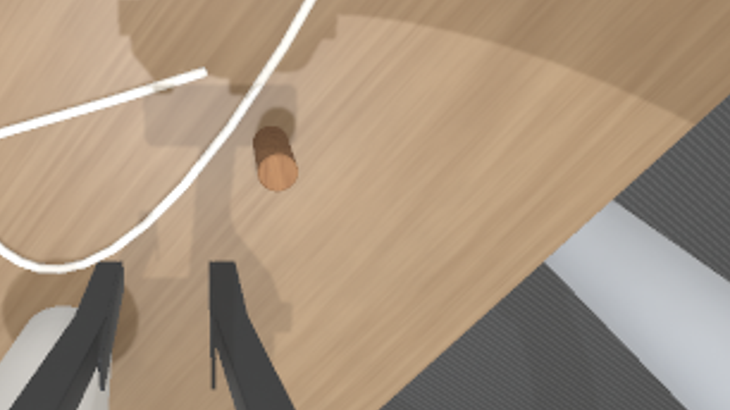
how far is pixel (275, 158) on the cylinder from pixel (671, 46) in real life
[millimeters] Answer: 194 mm
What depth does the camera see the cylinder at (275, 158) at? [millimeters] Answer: 253 mm
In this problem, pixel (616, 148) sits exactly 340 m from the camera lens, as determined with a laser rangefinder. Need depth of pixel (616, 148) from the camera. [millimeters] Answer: That 340 m doesn't fit this picture. I'd estimate 335 mm.
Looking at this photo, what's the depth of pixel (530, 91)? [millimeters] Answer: 310 mm
